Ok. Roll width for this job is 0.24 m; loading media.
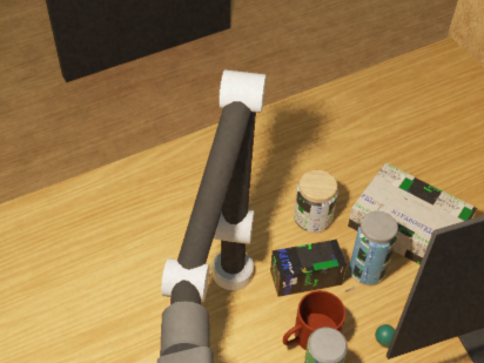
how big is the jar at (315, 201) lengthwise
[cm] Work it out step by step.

Depth: about 149.8 cm
Edges: (310, 230), (320, 170)
Size in the image = sqrt((320 - 310)^2 + (230 - 170)^2) = 61 px
Focal length: about 750 px
Physical size = depth * size in the image / focal length = 149.8 * 61 / 750 = 12.2 cm
